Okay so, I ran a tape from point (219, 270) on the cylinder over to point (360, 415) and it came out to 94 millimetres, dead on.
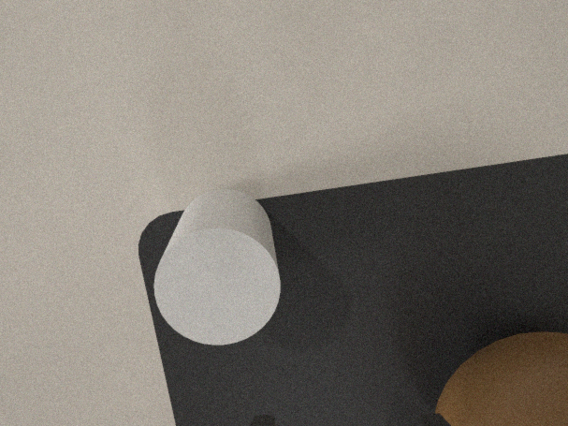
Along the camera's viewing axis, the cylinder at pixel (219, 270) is 117 millimetres out.
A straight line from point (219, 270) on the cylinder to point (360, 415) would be 94 millimetres long.
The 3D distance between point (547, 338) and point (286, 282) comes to 77 millimetres.
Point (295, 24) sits 145 millimetres from the camera.
